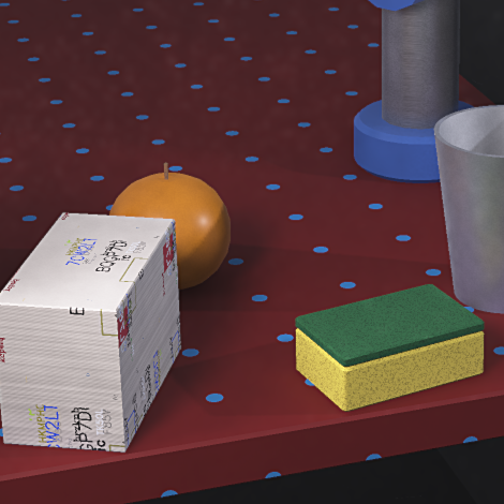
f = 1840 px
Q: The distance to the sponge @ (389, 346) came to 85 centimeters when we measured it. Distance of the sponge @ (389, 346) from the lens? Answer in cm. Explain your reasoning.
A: Distance from the camera ≈ 85.0 cm, as given
Answer: 85.0 cm
